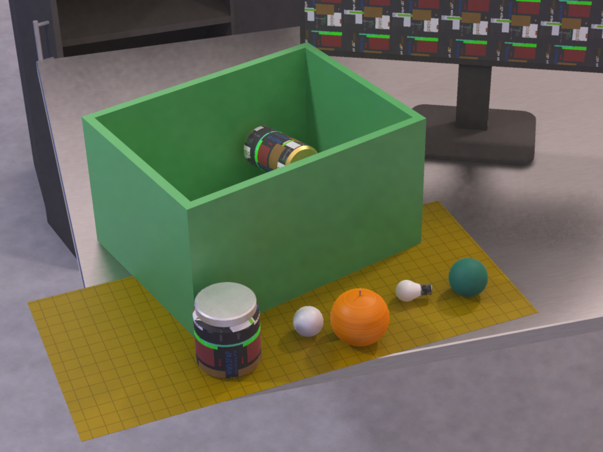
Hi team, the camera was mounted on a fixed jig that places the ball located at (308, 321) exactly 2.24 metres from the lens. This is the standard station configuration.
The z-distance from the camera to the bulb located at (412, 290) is 2.33 metres.
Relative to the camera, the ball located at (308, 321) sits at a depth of 2.24 metres.
